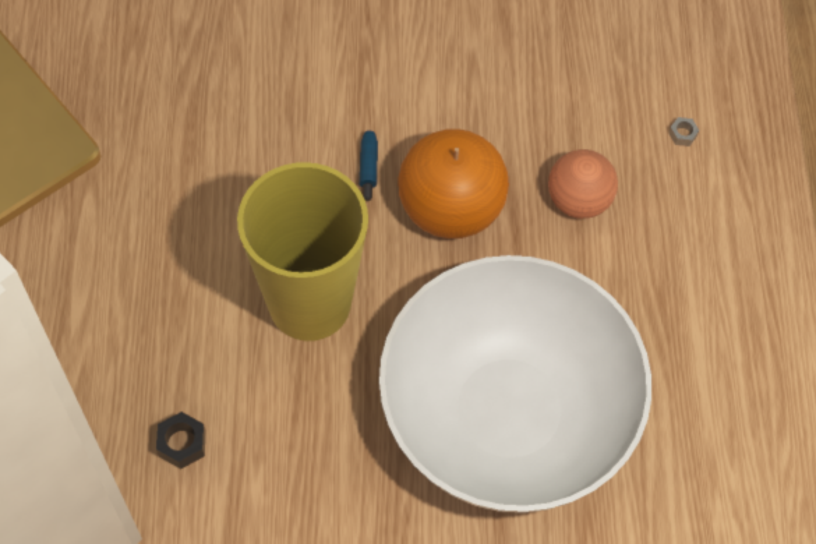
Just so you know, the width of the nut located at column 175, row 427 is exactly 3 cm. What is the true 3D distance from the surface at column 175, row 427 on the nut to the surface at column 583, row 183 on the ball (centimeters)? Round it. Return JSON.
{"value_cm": 32}
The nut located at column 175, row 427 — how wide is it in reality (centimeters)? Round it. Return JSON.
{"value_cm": 3}
